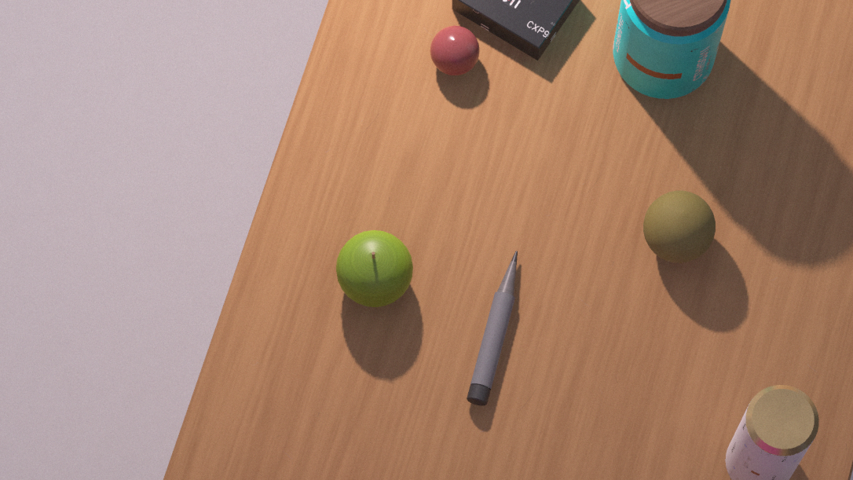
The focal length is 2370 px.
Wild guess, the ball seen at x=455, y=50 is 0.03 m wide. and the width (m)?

~0.04 m.

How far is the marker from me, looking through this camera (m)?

~1.84 m.

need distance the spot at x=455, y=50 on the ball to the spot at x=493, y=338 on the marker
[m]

~0.24 m.

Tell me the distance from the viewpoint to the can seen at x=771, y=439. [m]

~1.7 m.

